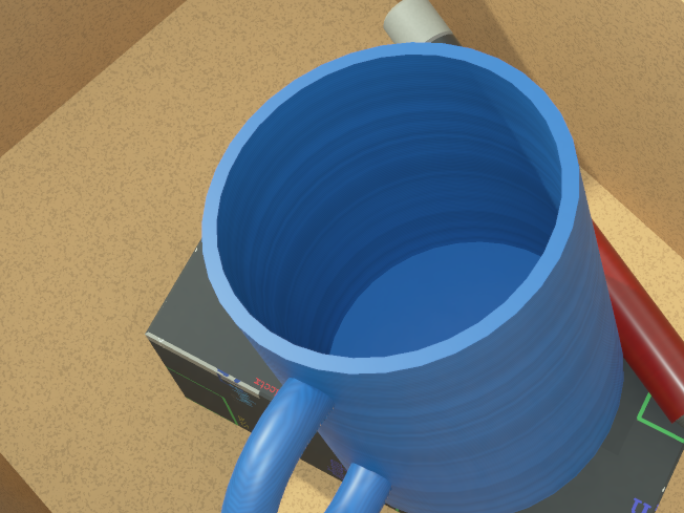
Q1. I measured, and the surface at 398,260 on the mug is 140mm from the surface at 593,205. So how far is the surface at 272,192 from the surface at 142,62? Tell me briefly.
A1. 213mm

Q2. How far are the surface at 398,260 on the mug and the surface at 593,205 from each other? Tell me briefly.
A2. 140mm

